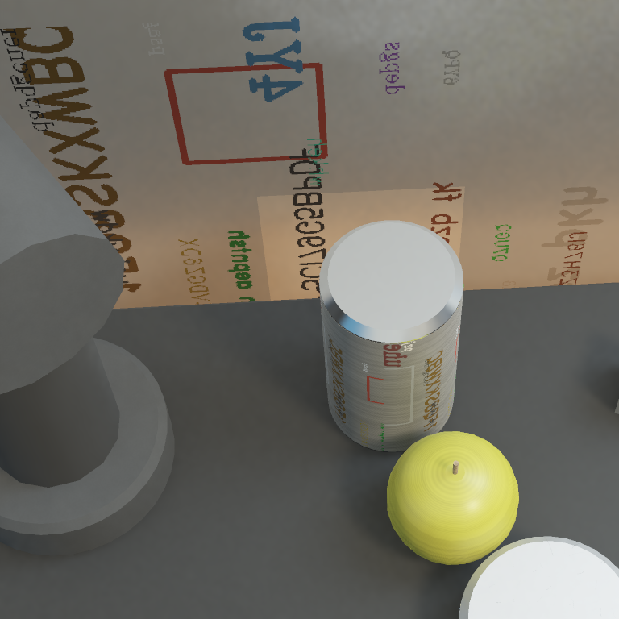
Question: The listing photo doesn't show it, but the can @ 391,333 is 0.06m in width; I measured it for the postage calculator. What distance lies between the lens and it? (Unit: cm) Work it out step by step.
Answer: Actual span = 6.0 cm (given)
Opposite edges: (323, 336), (459, 336)
Apparent span = 459 - 323 = 136 px
Focal length ≈ 1410 px
Distance = focal length × actual span / apparent span = 1410 × 6.0 / 136 = 62.2 cm
